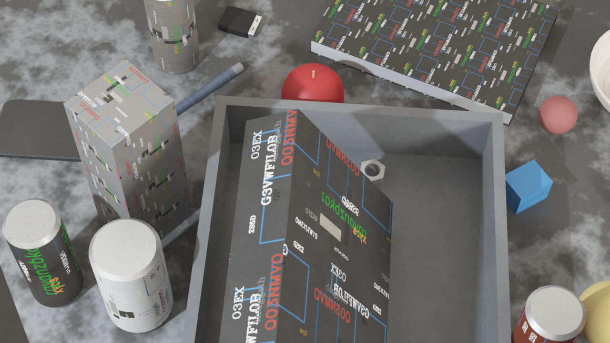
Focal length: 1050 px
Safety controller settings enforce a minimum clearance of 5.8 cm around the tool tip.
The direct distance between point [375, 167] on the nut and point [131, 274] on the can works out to 31.8 cm.
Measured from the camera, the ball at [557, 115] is 114.4 cm away.
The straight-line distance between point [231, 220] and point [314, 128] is 20.4 cm.
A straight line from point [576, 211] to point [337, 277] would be 32.6 cm long.
